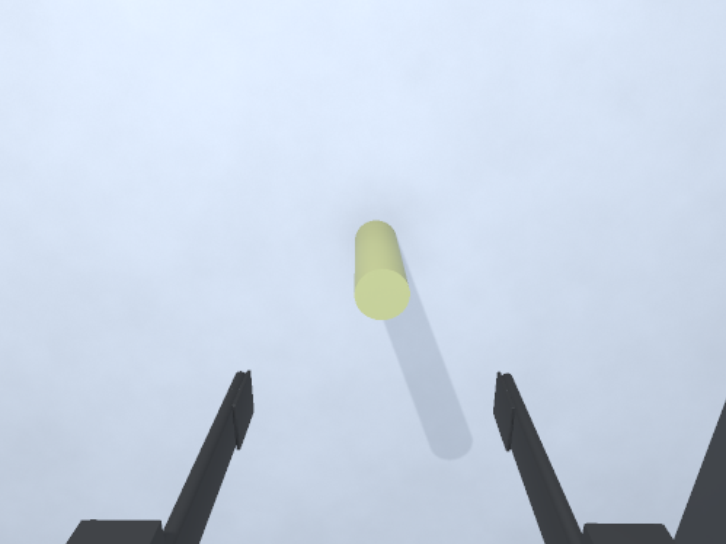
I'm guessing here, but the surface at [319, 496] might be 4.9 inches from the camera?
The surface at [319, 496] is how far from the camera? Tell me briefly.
The depth is 13.1 inches.

